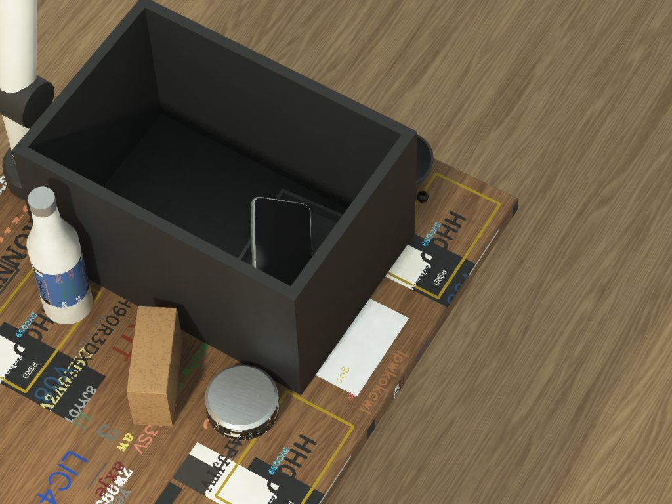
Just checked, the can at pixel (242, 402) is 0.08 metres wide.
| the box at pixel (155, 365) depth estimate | 2.25 metres |
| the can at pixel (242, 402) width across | 0.08 metres |
